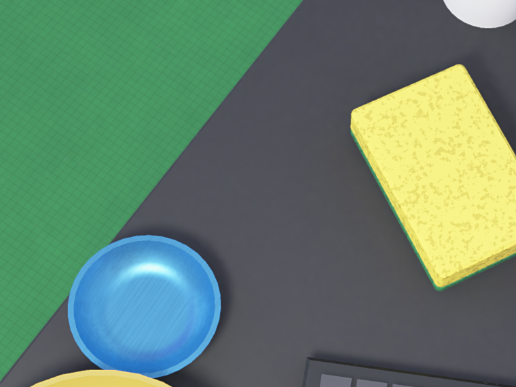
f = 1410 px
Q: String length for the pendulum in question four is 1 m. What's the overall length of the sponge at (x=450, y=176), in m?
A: 0.113
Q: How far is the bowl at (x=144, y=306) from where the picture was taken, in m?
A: 0.761
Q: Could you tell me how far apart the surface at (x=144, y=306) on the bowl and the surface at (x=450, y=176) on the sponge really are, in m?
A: 0.181
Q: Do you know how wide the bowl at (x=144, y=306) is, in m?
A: 0.08
